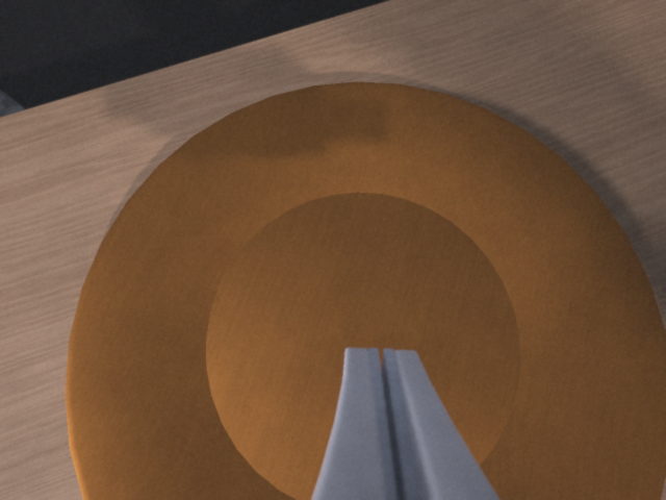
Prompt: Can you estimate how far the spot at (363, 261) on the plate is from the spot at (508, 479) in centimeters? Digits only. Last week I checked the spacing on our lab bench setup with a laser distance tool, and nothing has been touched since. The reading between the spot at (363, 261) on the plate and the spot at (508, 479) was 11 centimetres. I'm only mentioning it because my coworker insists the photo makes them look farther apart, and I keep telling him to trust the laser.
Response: 11

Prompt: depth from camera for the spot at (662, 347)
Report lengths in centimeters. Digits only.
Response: 16

